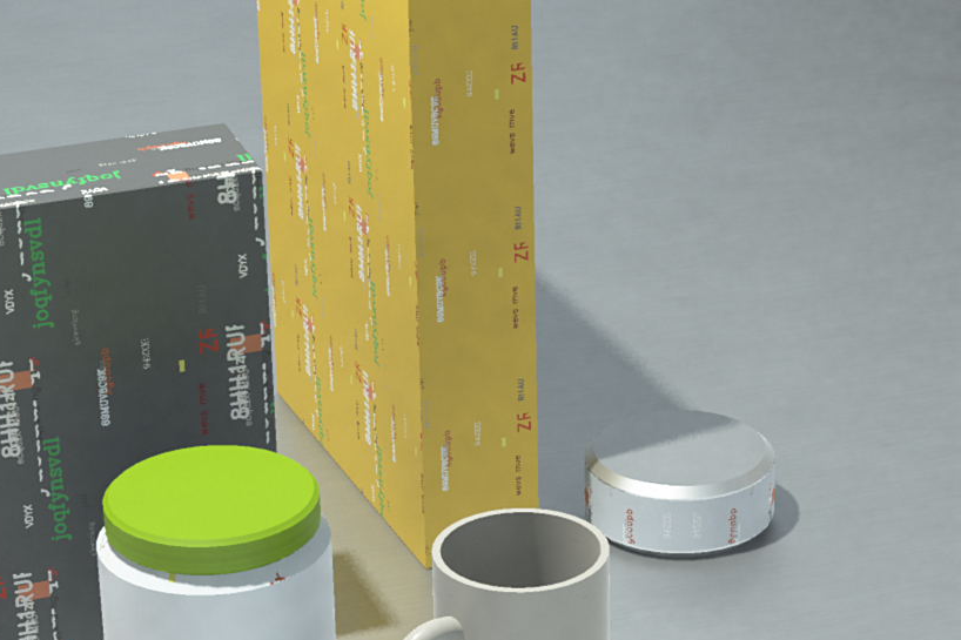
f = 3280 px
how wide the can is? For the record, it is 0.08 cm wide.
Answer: I think there's been a mix-up: it looks like 0.08 m, not 0.08 cm.
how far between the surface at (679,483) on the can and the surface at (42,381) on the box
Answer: 0.3 m
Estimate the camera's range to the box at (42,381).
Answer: 1.3 m
